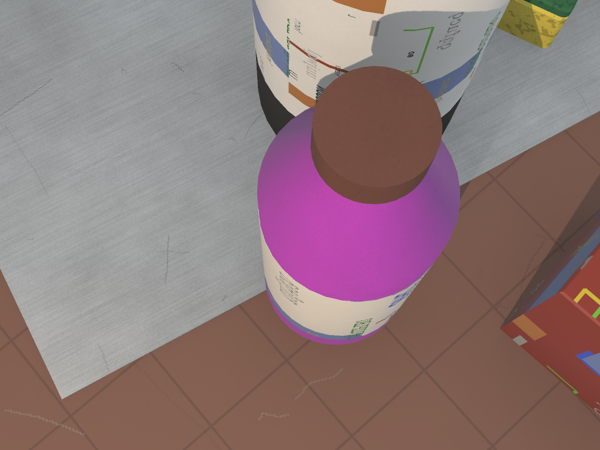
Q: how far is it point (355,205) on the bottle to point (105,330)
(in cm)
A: 17
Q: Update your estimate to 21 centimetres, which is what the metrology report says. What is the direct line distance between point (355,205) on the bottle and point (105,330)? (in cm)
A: 21
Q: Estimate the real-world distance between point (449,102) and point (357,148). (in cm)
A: 17
